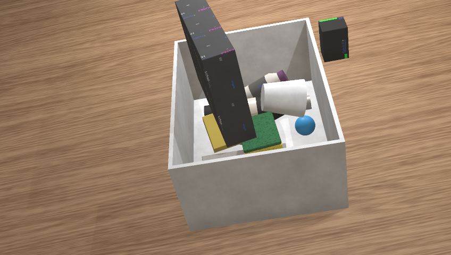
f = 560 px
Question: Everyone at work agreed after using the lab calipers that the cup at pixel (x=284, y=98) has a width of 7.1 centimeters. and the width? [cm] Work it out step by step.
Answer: True size = 7.1 cm (as stated)
So the width is 7.1 cm.
